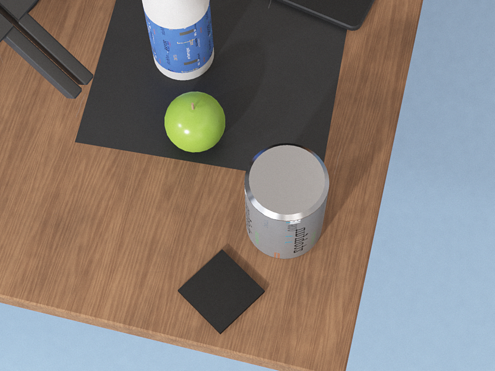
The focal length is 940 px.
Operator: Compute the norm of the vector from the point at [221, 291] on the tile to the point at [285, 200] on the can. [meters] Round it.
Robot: 0.13
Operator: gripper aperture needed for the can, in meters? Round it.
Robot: 0.07
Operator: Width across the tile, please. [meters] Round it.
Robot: 0.06
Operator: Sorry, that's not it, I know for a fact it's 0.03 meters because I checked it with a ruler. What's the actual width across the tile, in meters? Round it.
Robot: 0.03
